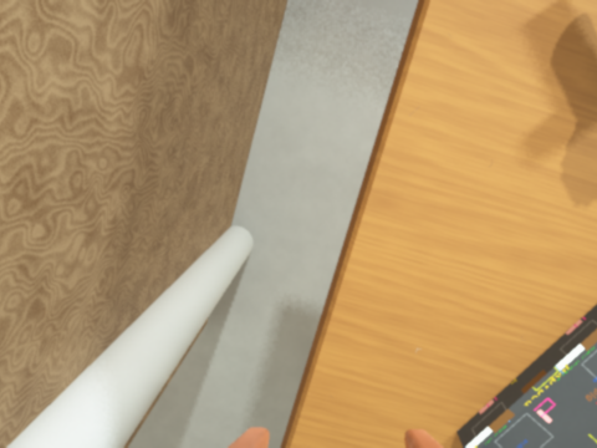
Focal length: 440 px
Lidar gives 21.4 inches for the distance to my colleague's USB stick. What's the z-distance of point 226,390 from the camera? 50.1 inches
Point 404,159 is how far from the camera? 7.4 inches
